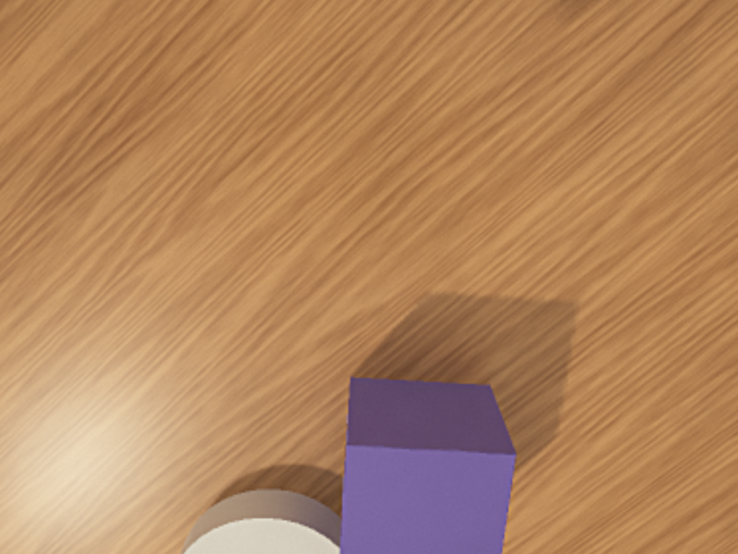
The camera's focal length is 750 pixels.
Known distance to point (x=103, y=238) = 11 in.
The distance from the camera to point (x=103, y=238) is 11 in.
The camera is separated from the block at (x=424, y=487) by 9.7 in.
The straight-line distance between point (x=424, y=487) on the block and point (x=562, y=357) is 3.3 in.
